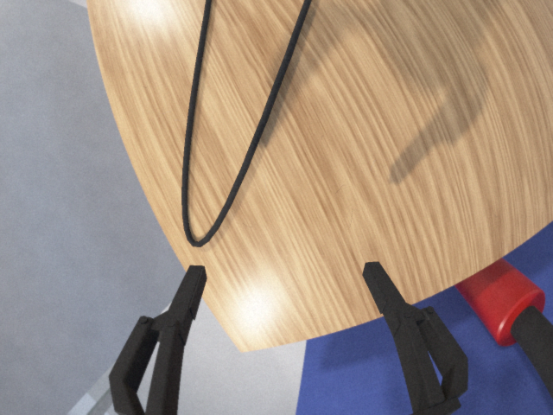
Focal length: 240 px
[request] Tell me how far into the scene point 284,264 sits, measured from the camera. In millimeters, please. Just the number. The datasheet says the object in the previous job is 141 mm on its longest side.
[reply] 221
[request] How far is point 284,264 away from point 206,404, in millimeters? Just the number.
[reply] 1924
